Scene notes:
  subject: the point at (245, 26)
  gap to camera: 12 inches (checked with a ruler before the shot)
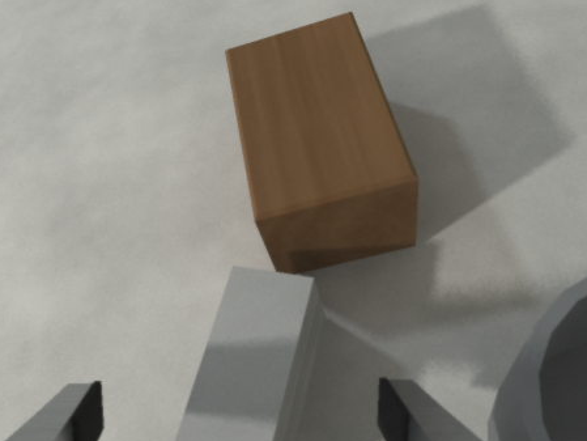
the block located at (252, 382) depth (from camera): 6 inches
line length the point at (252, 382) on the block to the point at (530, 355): 3 inches
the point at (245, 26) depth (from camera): 12 inches
